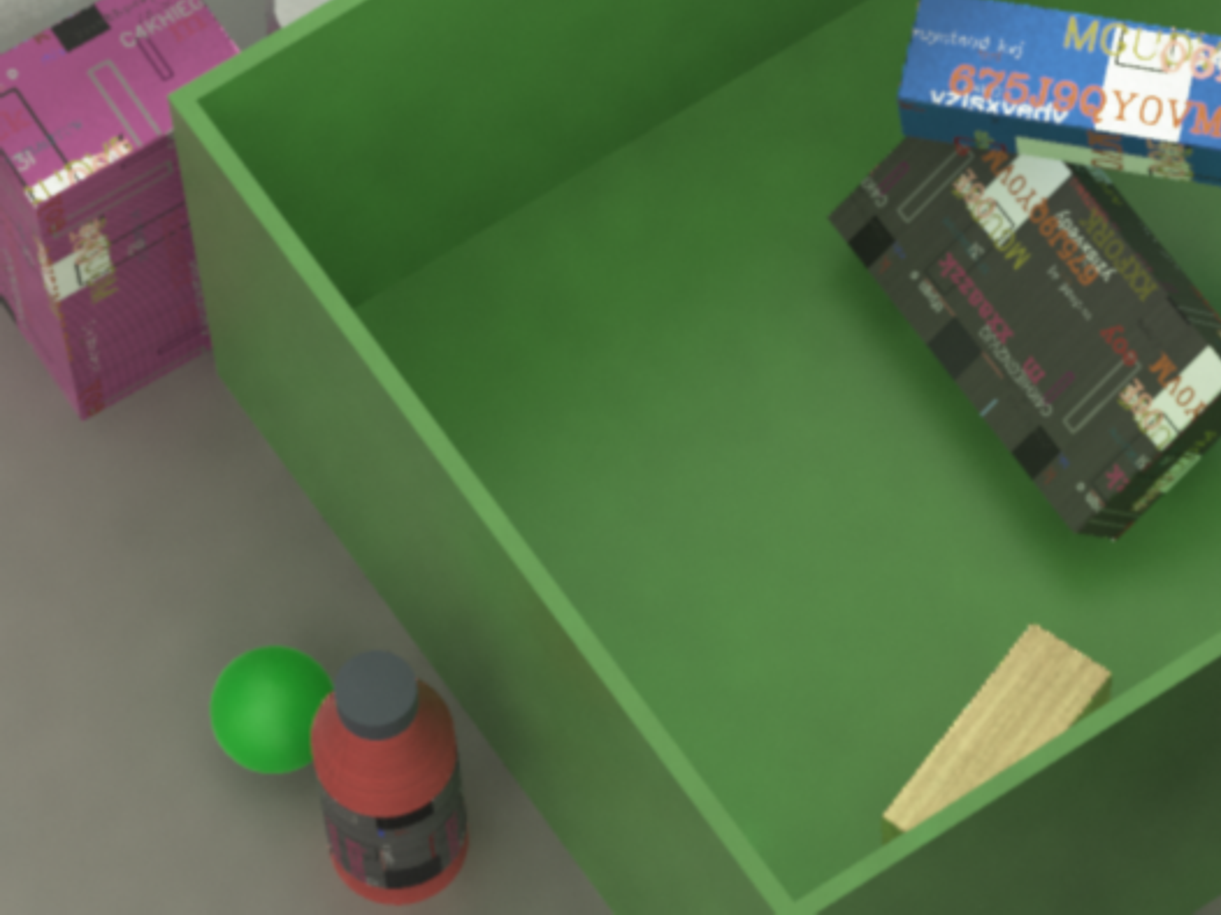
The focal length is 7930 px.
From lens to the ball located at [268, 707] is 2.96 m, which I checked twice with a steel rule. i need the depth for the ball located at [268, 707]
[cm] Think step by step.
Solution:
Depth = 296.0 cm (given)
There's nothing to calculate: the depth is 296.0 cm.
